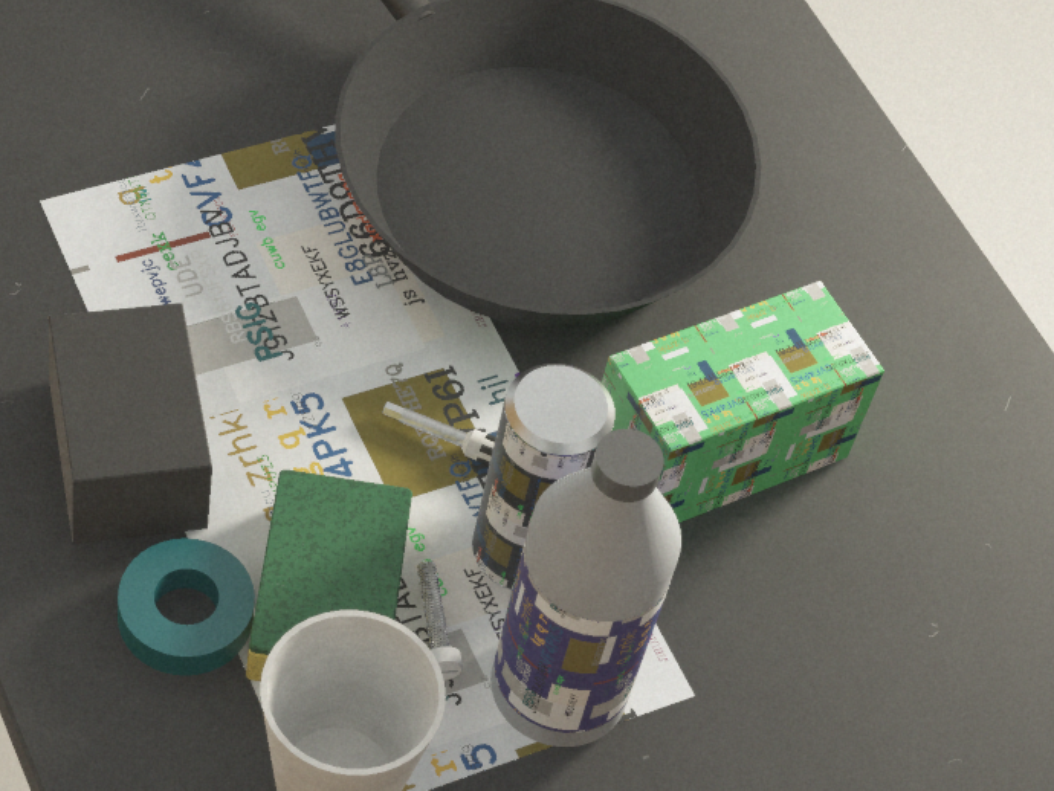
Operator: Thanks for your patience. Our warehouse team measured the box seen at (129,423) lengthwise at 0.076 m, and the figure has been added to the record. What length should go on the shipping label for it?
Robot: 0.076 m
